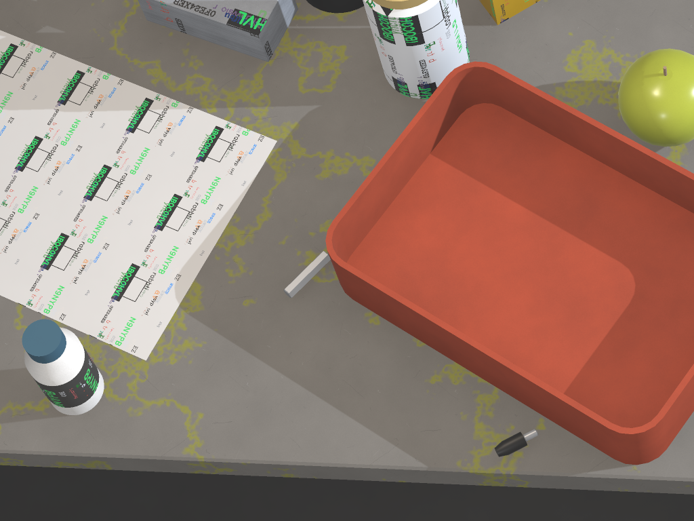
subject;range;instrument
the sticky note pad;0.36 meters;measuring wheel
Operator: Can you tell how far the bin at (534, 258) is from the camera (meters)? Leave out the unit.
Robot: 1.78
